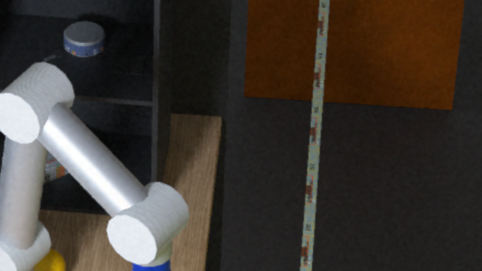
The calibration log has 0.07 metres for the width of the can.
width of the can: 0.07 metres
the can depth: 4.28 metres
